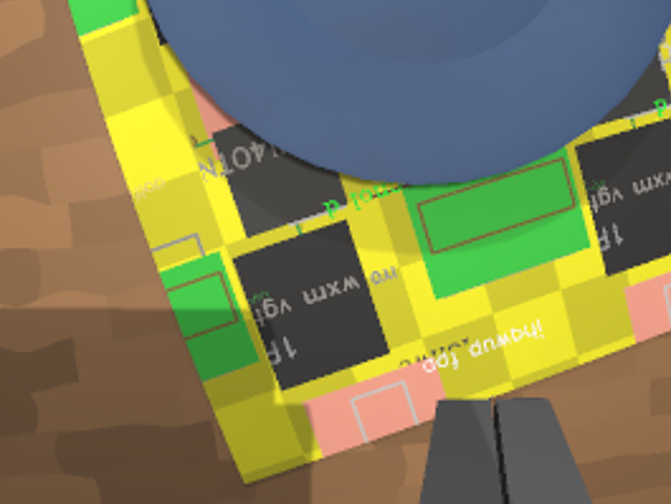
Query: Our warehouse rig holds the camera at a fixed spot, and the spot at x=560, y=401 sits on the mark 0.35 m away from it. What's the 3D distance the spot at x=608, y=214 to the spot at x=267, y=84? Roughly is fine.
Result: I get 0.16 m.
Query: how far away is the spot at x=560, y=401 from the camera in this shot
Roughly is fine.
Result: It's 0.35 m.
